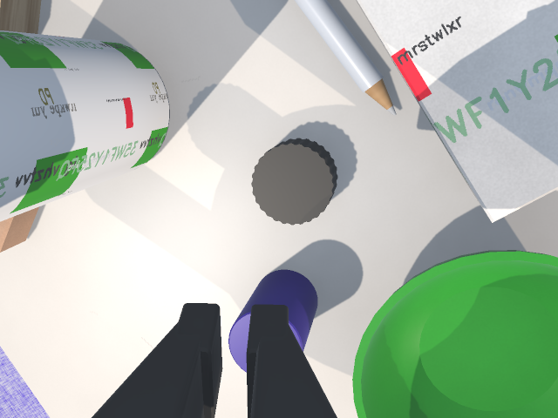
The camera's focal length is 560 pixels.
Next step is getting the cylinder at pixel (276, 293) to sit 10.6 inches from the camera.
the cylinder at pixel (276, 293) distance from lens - 8.1 inches
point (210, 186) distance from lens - 9 inches
